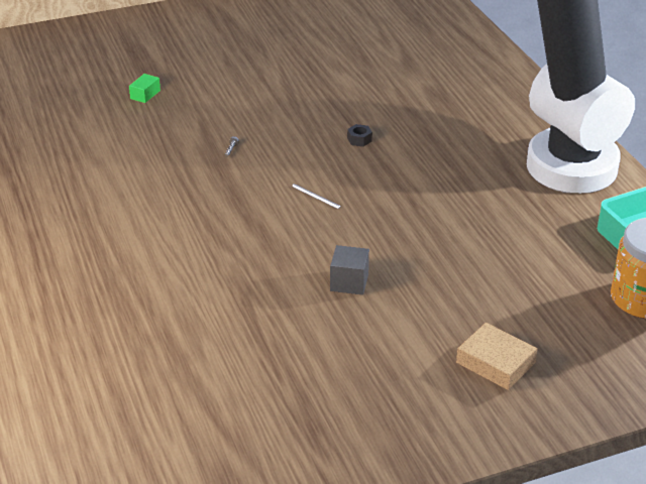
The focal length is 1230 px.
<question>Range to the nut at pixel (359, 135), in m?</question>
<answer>1.79 meters</answer>
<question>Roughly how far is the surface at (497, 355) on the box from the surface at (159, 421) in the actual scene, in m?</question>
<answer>0.39 meters</answer>
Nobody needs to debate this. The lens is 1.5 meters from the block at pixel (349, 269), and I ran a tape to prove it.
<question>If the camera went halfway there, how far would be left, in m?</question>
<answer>0.75 meters</answer>
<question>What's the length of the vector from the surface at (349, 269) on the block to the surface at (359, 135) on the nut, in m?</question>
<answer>0.33 meters</answer>
